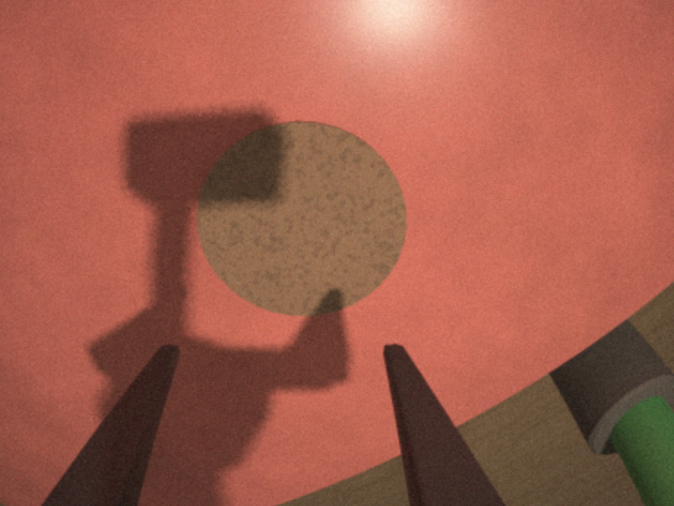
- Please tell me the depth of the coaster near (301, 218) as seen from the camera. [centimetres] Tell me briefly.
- Estimated at 16.9 cm.
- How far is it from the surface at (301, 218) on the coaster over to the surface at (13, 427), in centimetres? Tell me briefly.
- Approximately 32 cm.
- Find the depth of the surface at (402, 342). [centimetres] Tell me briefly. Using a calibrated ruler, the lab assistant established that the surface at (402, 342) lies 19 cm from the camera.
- Based on your figure, 19 cm.
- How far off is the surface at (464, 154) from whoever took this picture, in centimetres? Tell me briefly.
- That's 14.9 cm.
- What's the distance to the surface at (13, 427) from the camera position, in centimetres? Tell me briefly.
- The camera is 22.5 cm from the surface at (13, 427).
